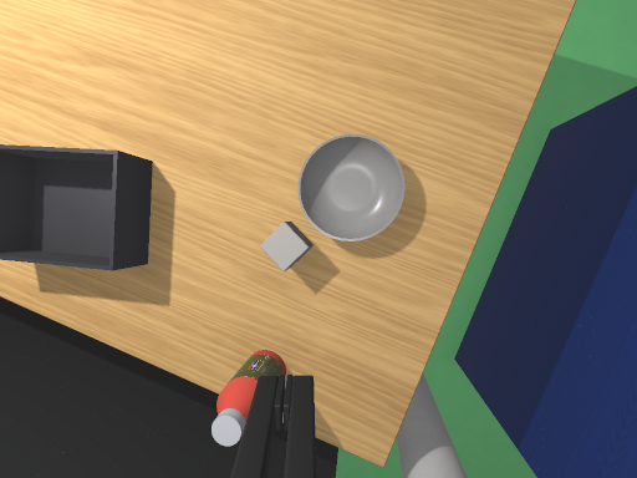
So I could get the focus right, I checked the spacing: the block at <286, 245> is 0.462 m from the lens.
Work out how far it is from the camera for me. 0.462 m
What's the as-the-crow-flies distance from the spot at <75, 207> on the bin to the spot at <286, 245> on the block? 0.378 m
